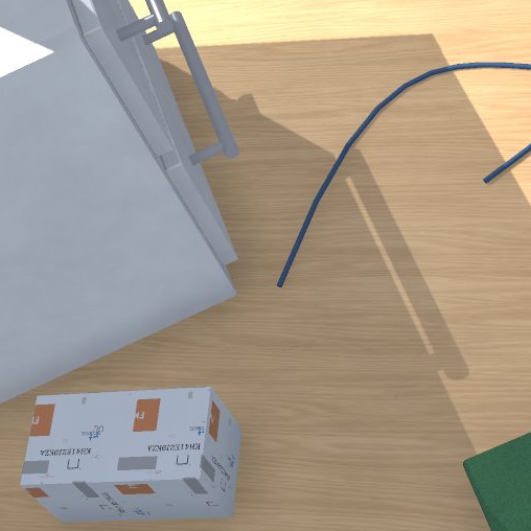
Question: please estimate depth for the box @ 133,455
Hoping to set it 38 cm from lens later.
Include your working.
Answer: Real size: about 9.2 cm
Opposite edges: (128, 391), (132, 520)
Size in pixels = sqrt((132 - 128)^2 + (520 - 391)^2) = 129 px
Focal length: about 1390 px
Distance from the camera = focal length * real size / size in pixels = 1390 * 9.2 / 129 = 99.1 cm
